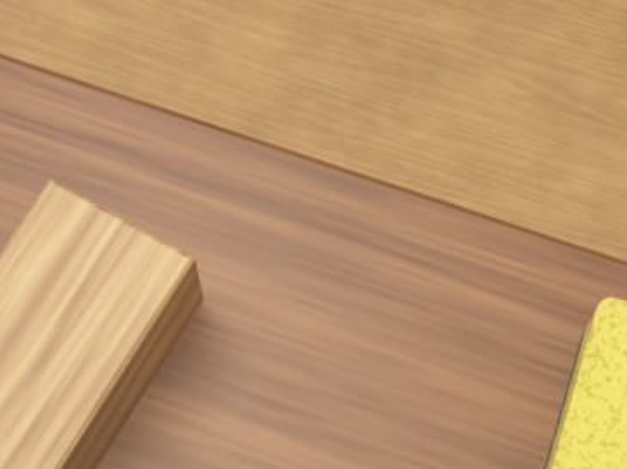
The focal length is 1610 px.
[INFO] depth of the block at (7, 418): 317 mm
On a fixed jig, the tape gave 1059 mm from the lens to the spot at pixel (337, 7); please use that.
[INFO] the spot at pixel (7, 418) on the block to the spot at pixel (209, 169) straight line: 80 mm
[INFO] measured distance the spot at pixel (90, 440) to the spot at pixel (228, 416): 35 mm
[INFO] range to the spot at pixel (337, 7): 1059 mm
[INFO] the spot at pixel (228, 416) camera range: 347 mm
